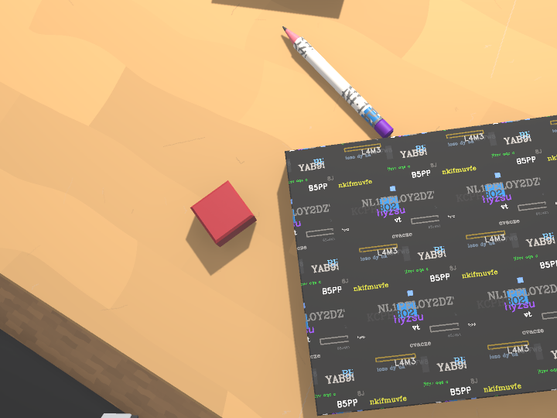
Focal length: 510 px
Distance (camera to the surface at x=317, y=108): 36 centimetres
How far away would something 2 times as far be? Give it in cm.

72 centimetres

